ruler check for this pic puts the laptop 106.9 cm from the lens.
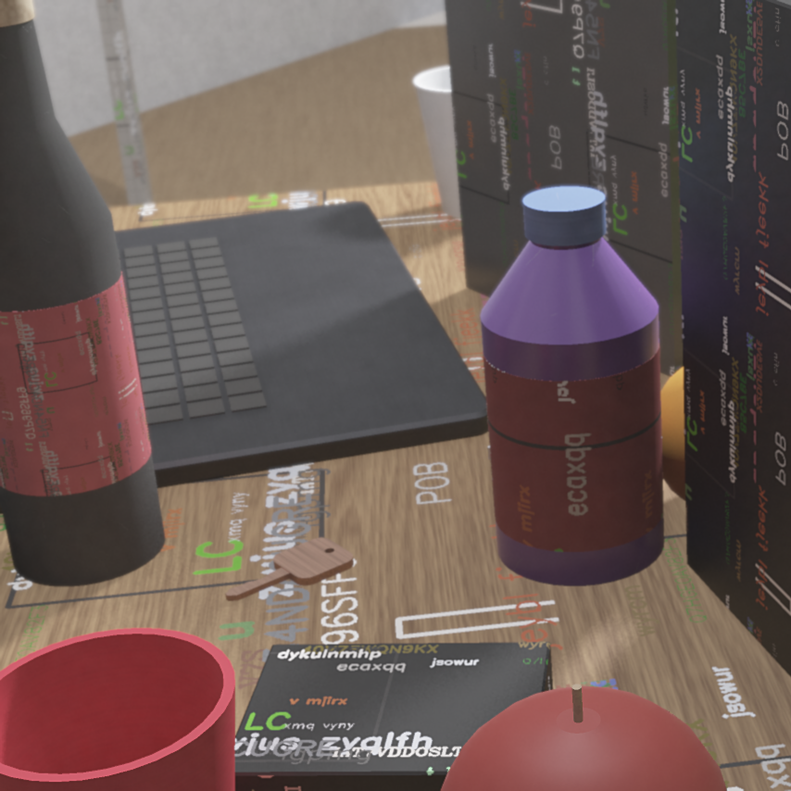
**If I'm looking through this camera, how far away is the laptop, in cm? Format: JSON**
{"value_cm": 106.9}

